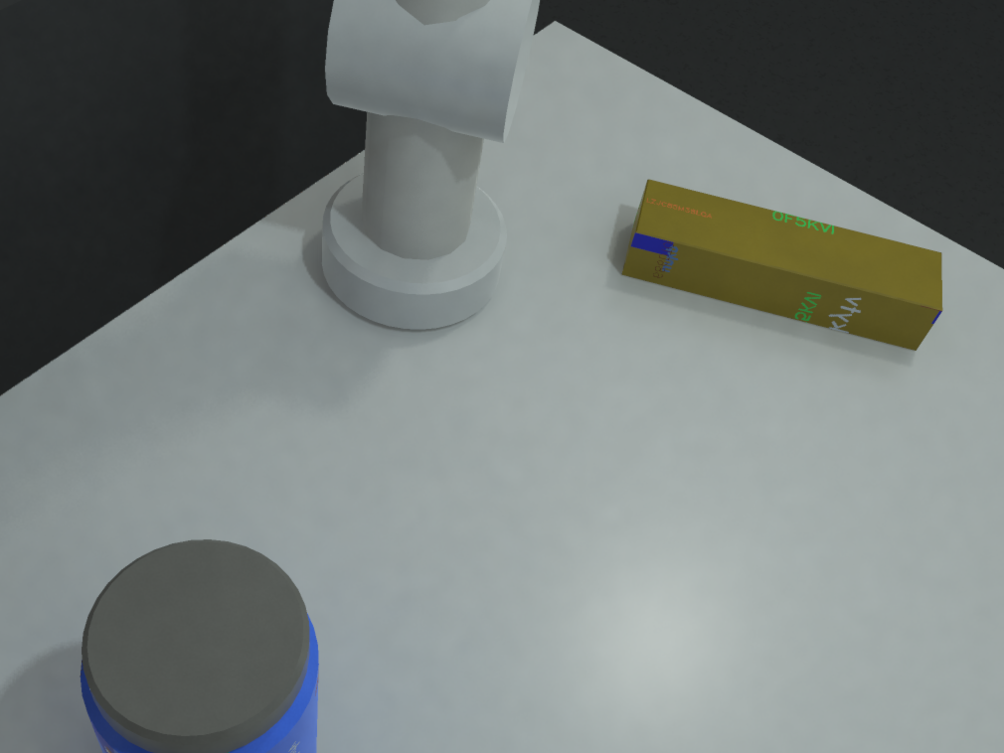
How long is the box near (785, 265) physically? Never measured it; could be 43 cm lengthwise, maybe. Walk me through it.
Distance ~ 61.1 cm
Opposite edges: (633, 227), (942, 305)
Apparent size = sqrt((942 - 633)**2 + (305 - 227)**2) = 319 px
Focal length ~ 1130 px
Physical size = distance * apparent size / focal length = 61.1 * 319 / 1130 = 17.2 cm
